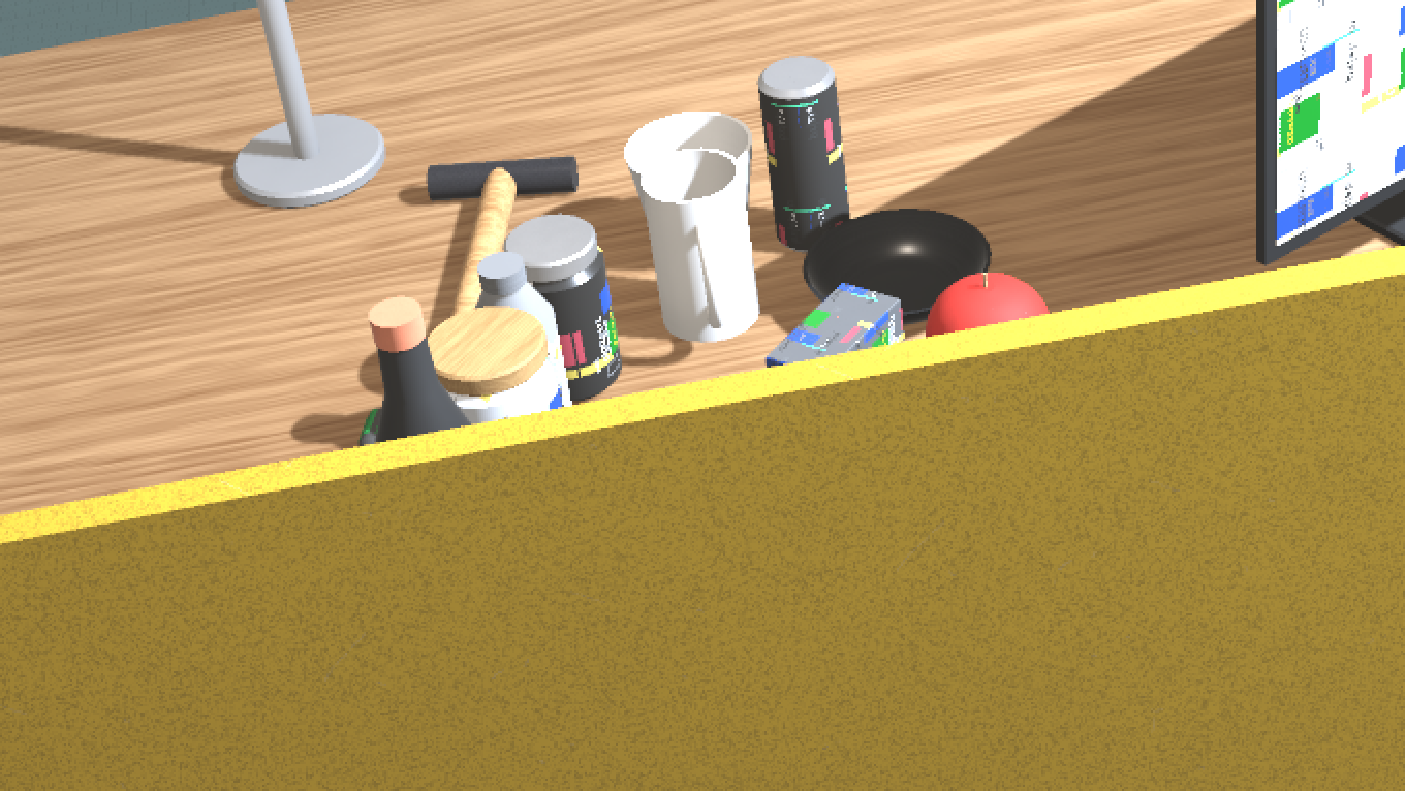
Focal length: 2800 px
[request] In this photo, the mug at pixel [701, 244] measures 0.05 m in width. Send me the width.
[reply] 0.05 m.
